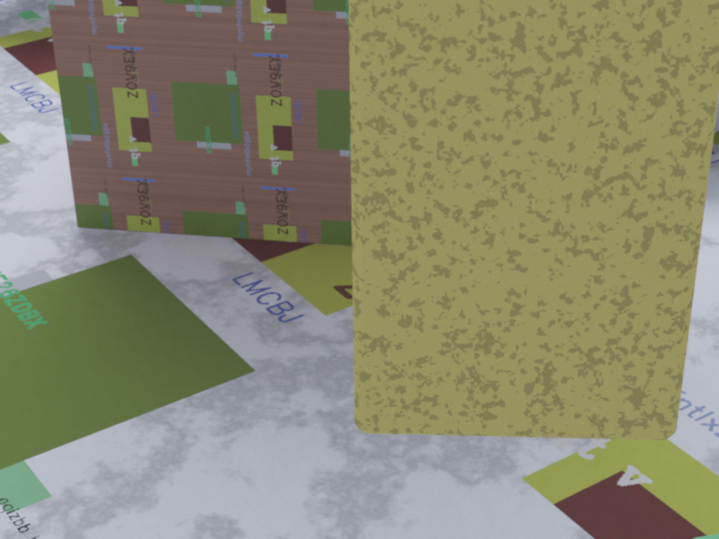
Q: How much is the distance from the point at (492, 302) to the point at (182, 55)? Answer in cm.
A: 48.8 centimetres
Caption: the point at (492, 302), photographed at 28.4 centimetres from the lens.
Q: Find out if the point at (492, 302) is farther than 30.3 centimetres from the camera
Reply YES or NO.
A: NO
